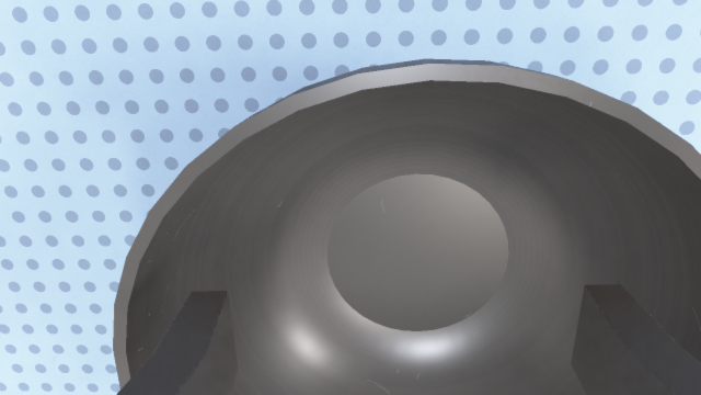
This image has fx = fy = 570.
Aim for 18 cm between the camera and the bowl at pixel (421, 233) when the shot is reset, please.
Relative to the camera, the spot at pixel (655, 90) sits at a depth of 16.3 cm.
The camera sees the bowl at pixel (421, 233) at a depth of 18.1 cm.
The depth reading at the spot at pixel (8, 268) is 19.9 cm.
